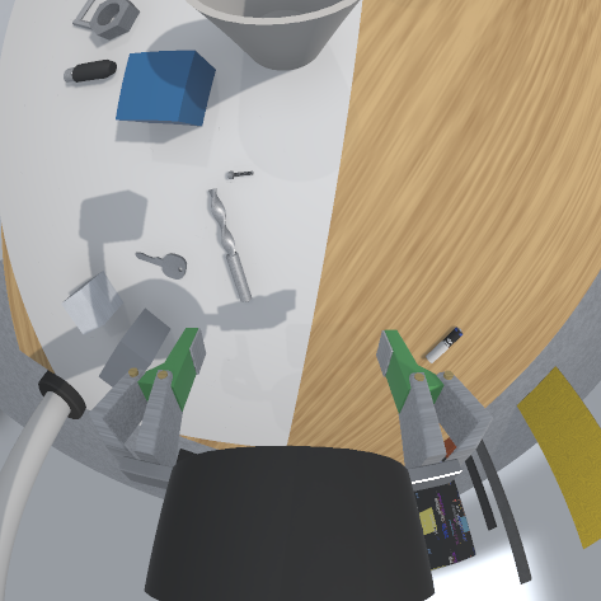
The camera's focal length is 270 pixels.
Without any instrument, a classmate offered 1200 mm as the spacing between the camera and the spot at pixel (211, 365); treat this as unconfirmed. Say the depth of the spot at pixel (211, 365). The spot at pixel (211, 365) sits about 257 mm away.
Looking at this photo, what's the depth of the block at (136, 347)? Maybe 189 mm.
